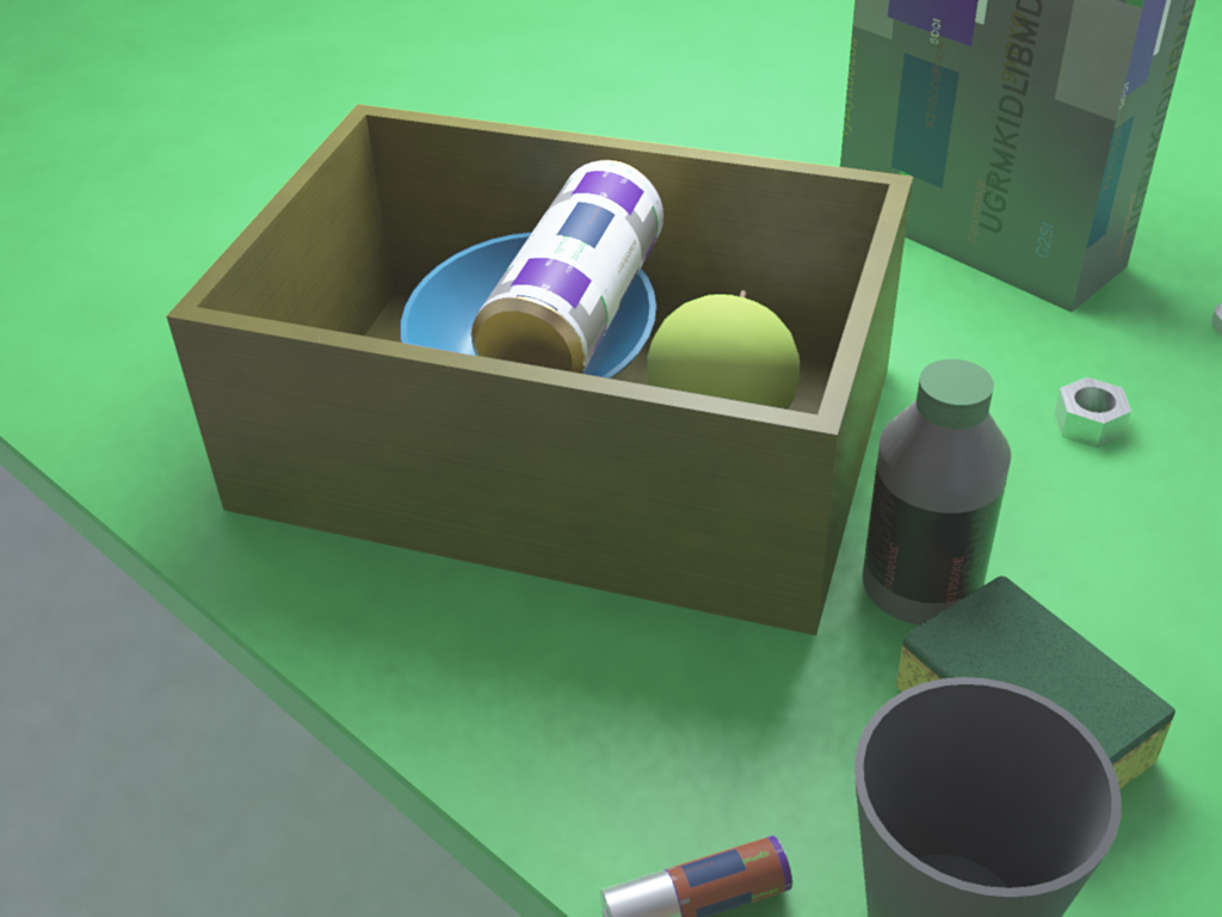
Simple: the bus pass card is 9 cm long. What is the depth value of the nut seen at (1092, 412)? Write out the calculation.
Physical span ≈ 3.6 cm
Edges: (1057, 401), (1126, 423)
Span in pixels = sqrt((1126 - 1057)^2 + (423 - 401)^2) = 72 px
Focal length ≈ 1420 px
Distance = focal length * physical span / span in pixels = 1420 * 3.6 / 72 = 71.0 cm
